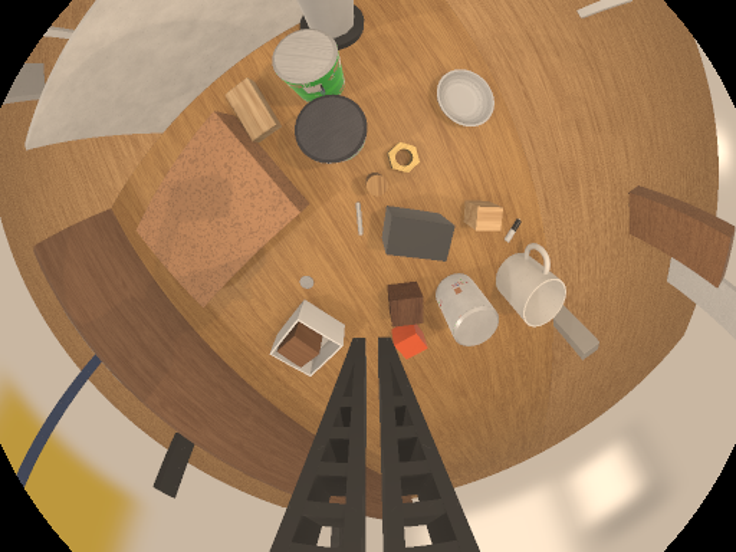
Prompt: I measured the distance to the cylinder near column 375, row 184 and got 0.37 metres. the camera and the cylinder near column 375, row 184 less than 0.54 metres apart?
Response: Yes

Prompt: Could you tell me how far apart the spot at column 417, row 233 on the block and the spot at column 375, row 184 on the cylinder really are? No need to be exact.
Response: Roughly 0.1 metres

